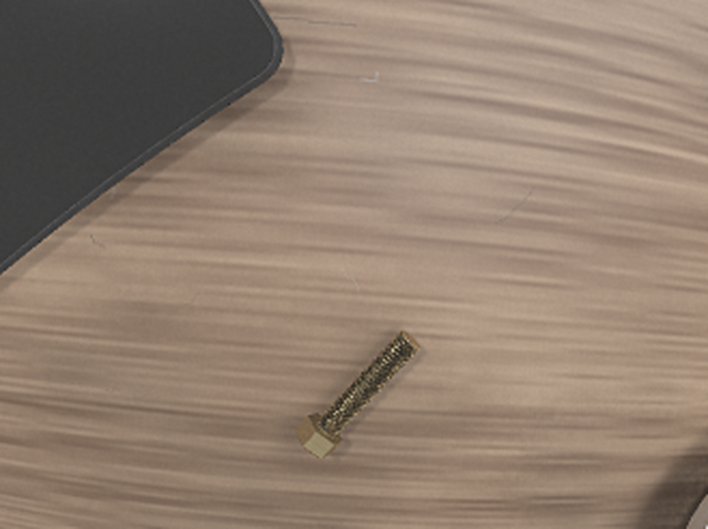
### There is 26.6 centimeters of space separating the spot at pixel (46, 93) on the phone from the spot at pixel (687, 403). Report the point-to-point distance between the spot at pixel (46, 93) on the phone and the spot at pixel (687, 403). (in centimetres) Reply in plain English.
I get 26.6cm.

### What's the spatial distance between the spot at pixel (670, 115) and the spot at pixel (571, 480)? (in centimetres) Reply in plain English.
I get 14.7cm.

